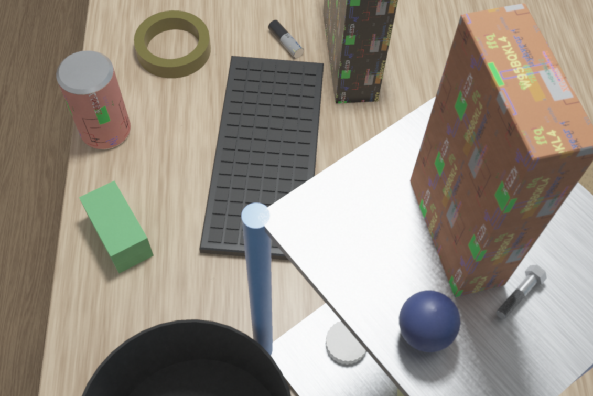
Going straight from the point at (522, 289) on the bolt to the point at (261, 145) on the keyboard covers 49.5 cm.
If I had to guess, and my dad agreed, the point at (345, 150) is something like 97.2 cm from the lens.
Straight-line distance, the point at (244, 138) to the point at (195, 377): 31.3 cm.
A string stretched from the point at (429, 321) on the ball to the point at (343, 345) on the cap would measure 35.2 cm.
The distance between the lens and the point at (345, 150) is 93.6 cm.
